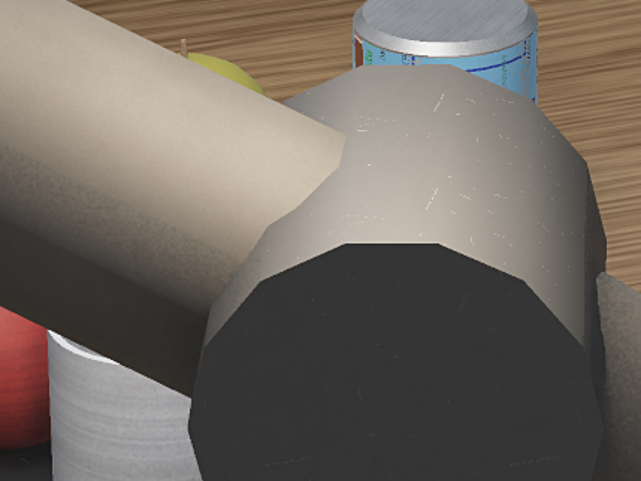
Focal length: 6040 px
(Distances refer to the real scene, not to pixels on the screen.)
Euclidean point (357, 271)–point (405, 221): 0.02 meters
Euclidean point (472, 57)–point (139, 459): 0.27 meters
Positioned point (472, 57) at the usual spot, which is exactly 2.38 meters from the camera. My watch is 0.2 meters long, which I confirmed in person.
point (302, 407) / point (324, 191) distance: 0.06 meters
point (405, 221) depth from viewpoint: 1.59 meters
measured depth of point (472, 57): 2.38 meters
